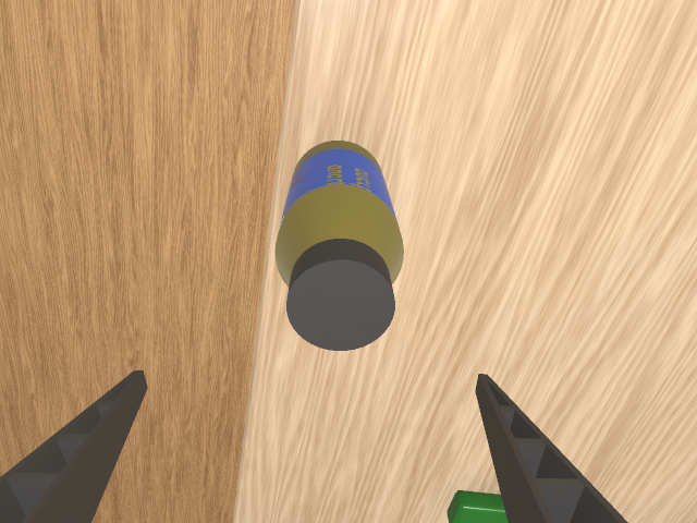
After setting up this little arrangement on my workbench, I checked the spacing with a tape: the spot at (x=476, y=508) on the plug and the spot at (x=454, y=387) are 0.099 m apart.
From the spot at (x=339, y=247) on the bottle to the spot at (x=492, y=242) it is 0.13 m.
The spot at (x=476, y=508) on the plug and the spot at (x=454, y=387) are 0.099 m apart.
